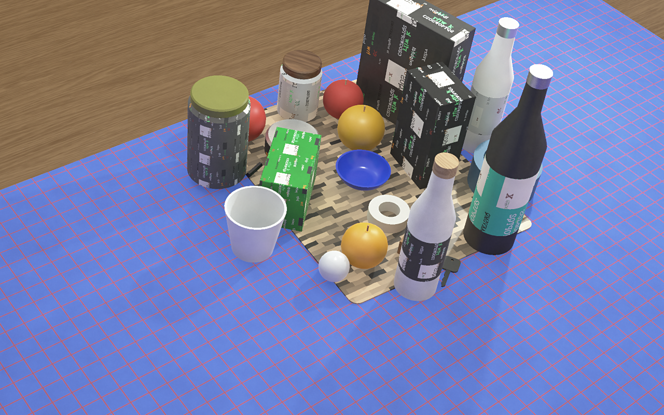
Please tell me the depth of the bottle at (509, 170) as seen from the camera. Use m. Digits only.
1.31
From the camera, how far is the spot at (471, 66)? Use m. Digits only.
1.76
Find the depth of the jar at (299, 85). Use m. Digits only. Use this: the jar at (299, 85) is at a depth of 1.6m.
1.6
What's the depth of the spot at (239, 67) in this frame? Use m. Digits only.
3.27
